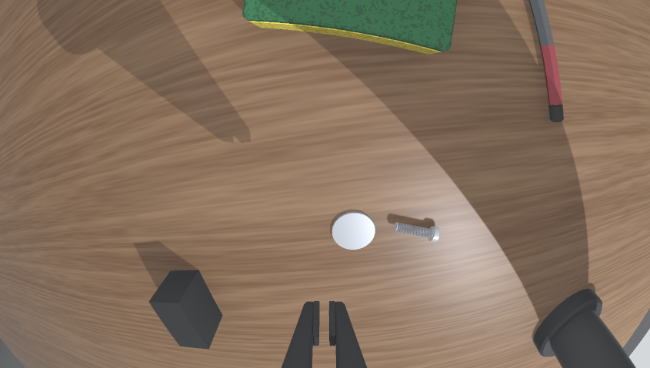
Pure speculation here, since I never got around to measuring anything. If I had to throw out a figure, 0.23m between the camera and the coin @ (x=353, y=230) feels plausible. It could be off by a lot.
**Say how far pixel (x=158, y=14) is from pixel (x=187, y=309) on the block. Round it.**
0.18m.

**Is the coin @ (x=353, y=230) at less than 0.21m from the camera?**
Yes.

